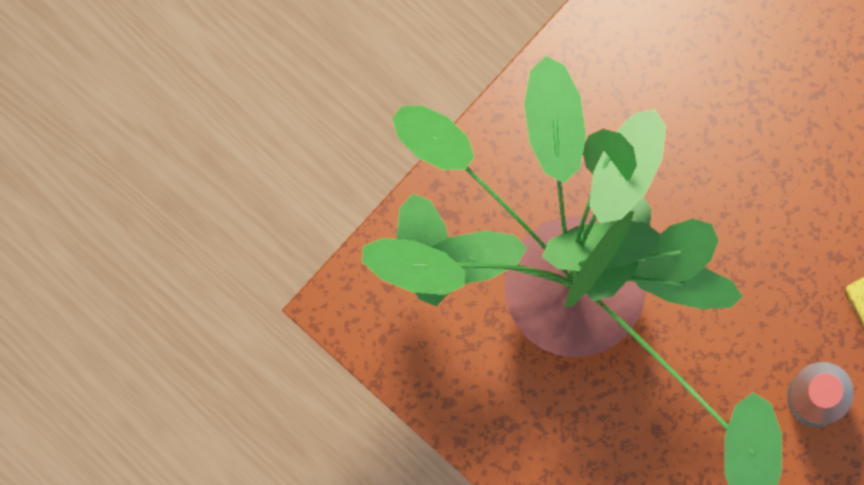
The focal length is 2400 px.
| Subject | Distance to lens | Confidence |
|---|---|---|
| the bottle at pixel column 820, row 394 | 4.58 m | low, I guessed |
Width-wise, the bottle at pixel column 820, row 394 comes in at 0.06 m.
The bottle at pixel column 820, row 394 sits 2.11 m from the camera.
